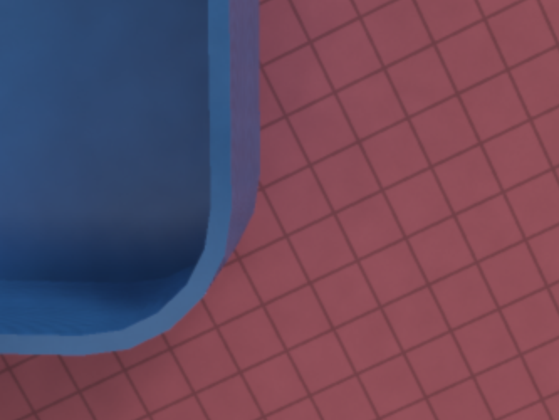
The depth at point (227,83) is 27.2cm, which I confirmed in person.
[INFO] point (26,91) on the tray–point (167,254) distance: 6.2cm
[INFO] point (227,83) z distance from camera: 27.2cm
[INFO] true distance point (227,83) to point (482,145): 9.3cm
